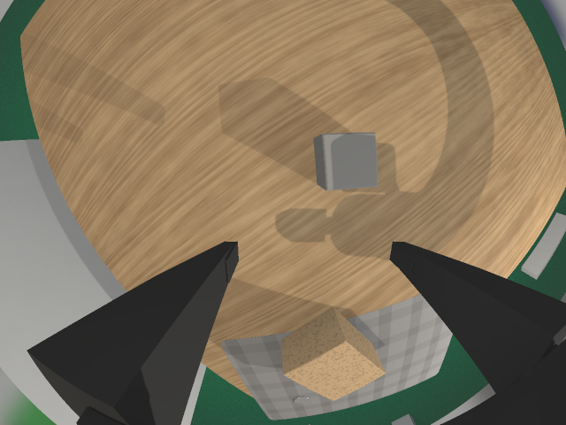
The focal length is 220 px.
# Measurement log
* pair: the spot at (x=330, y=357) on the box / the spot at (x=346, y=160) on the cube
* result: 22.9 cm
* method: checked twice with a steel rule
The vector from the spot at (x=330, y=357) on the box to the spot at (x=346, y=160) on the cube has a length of 22.9 cm.
